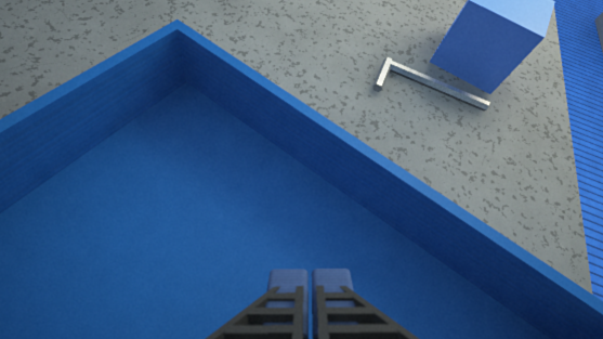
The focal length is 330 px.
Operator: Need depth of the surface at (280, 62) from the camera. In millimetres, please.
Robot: 226 mm
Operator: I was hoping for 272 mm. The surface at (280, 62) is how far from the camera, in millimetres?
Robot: 226 mm
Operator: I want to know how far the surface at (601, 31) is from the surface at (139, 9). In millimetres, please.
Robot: 2120 mm
